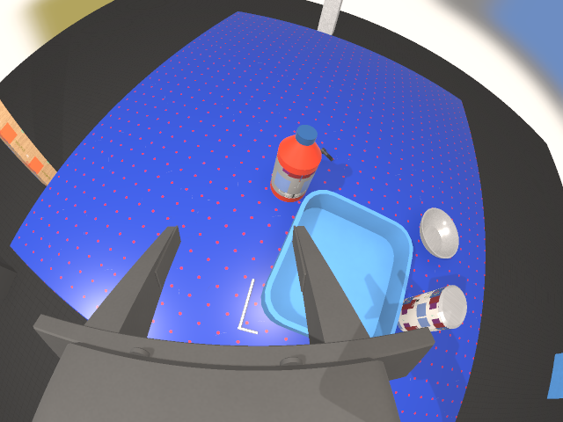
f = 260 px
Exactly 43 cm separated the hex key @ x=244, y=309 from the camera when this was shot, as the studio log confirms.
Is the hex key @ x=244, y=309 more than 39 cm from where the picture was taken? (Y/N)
Y
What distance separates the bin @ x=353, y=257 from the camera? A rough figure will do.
about 51 cm
